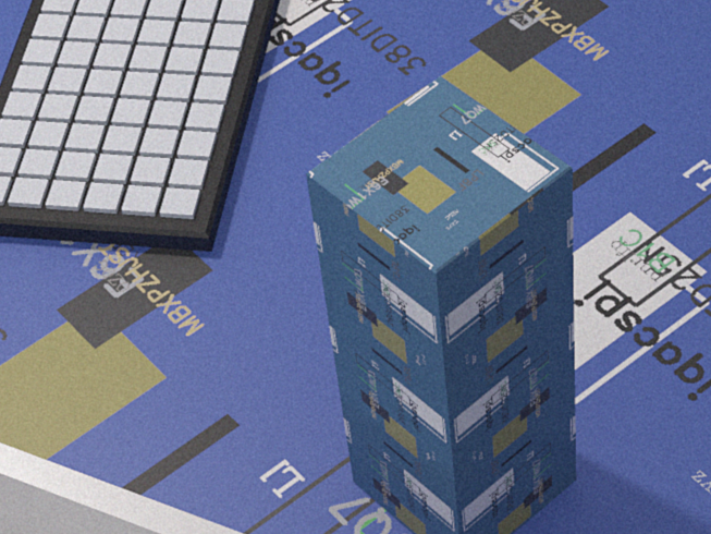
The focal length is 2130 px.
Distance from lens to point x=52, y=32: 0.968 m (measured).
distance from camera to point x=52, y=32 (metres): 0.968
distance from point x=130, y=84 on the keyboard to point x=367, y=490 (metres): 0.238
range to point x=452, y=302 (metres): 0.665
